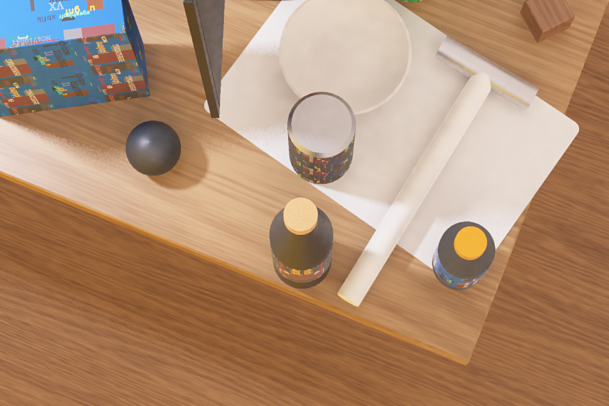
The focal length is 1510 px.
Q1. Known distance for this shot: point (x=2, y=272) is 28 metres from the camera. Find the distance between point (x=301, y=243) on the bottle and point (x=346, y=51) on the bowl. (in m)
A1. About 0.3 metres, straight-line.

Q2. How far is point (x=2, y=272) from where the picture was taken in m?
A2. I think there's been a mix-up: it looks like 2.15 metres, not 28 metres.

